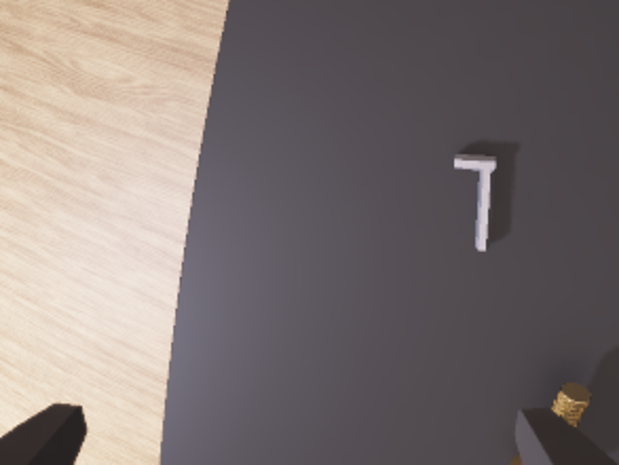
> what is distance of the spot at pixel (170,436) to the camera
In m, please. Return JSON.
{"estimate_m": 0.492}
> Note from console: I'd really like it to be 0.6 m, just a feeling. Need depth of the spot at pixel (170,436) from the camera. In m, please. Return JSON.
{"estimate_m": 0.492}
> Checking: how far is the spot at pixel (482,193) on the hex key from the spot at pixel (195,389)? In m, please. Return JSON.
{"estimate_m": 0.266}
